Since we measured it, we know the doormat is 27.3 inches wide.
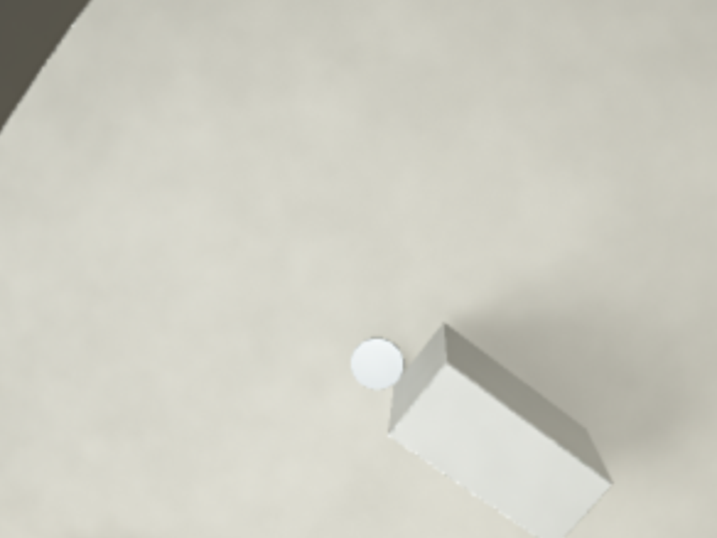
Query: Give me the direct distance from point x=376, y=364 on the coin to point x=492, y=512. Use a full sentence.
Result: From point x=376, y=364 on the coin to point x=492, y=512 it is 3.9 inches.
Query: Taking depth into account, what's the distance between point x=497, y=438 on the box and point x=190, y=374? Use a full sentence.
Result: The Euclidean distance from point x=497, y=438 on the box to point x=190, y=374 measures 6.3 inches.
